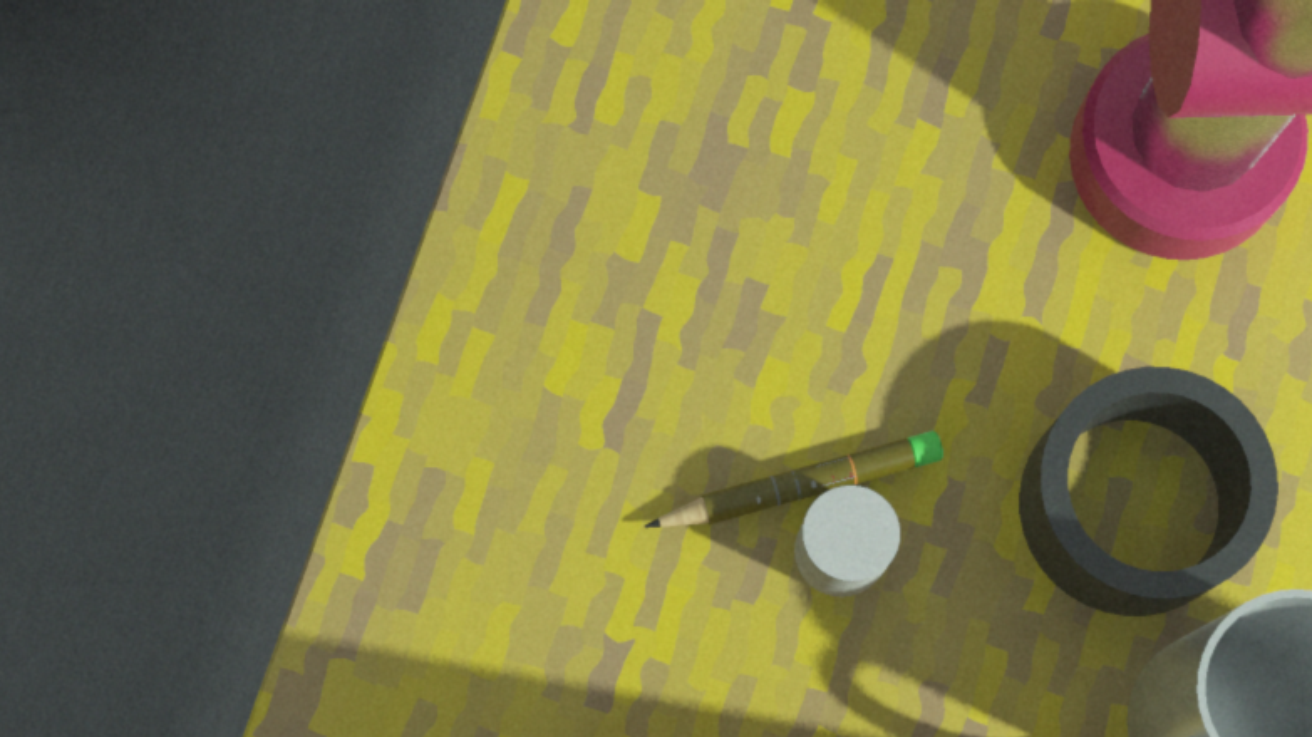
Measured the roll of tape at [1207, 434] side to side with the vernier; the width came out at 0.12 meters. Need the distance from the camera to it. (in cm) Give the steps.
True size = 12.0 cm (as stated)
Edge pixels: (1034, 557), (1258, 423)
Size in the image = √((1258 - 1034)² + (557 - 423)²) = 261 px
Focal length ≈ 2160 px
Depth = focal length · true size / size in the image = 2160 · 12.0 / 261 = 99.3 cm
